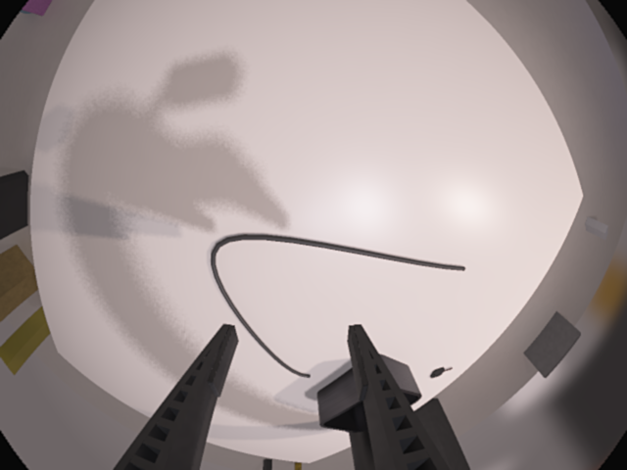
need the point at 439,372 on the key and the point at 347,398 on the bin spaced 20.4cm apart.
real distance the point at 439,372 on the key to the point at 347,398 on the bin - 18.5cm
